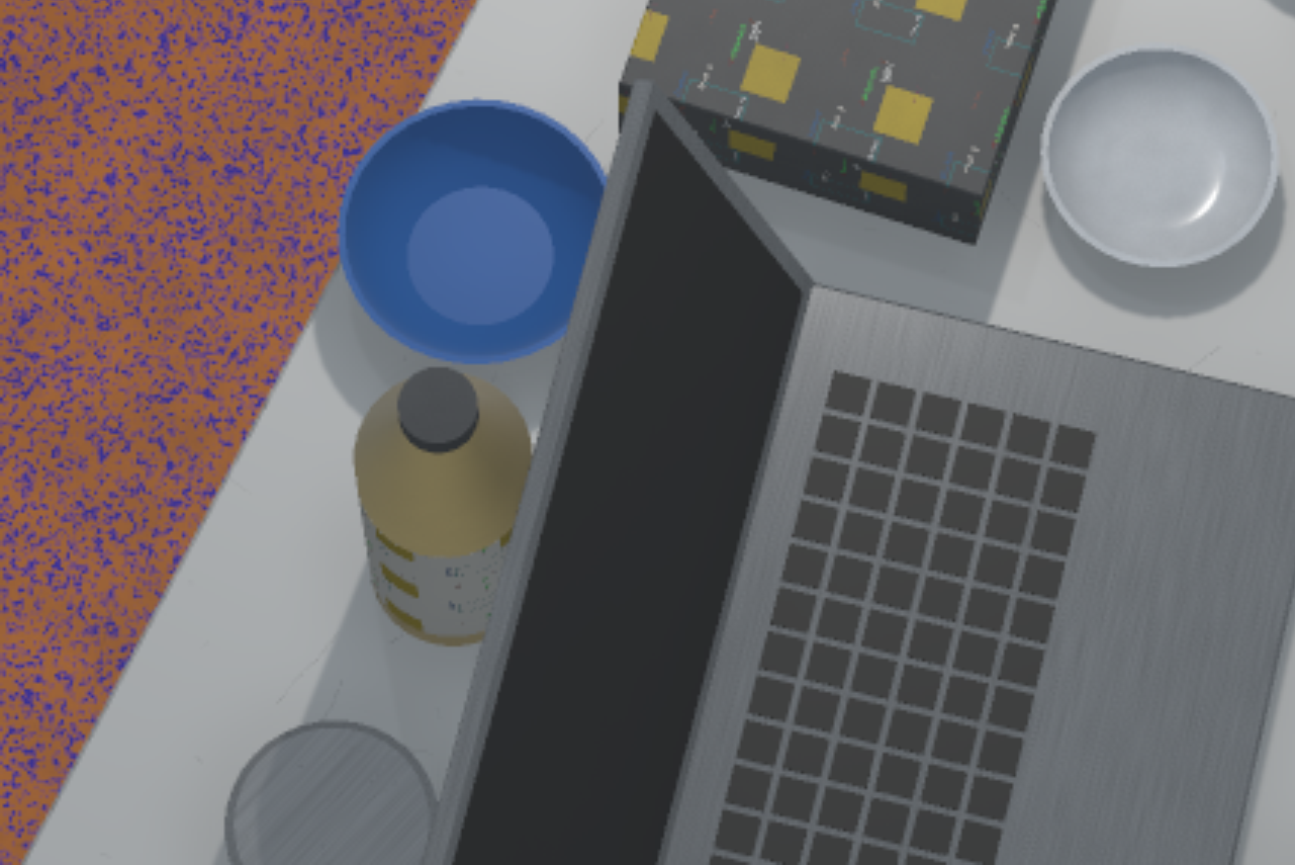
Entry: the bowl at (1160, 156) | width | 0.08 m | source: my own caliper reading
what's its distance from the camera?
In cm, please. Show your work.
Real size ≈ 8.0 cm (from the question)
Edges: (1041, 154), (1278, 154)
Size in pixels = 1278 - 1041 = 237 px
Focal length ≈ 6050 px
Depth = focal length × real size / size in pixels = 6050 × 8.0 / 237 = 204.2 cm
